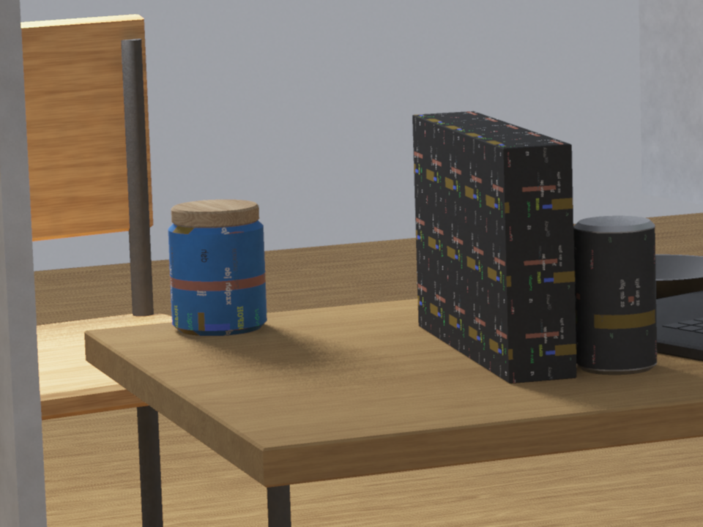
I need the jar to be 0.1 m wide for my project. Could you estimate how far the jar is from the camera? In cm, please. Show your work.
Actual size ~ 8.4 cm
Edges: (170, 269), (264, 265)
Size in the image = sqrt((264 - 170)**2 + (269 - 265)**2) = 94 px
Focal length ~ 2820 px
Depth = focal length * actual size / size in the image = 2820 * 8.4 / 94 = 252.0 cm
